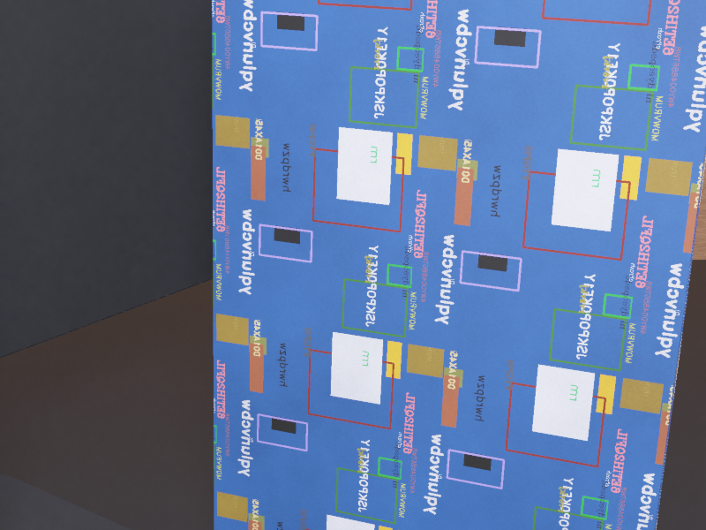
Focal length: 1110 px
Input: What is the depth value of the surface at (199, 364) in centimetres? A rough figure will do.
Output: 76 cm
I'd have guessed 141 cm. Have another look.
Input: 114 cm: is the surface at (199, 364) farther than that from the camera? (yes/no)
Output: No
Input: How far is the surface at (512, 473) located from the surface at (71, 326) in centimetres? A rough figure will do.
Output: 21 cm
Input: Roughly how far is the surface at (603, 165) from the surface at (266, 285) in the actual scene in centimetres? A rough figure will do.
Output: 14 cm
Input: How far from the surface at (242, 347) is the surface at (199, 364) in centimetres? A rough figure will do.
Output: 31 cm
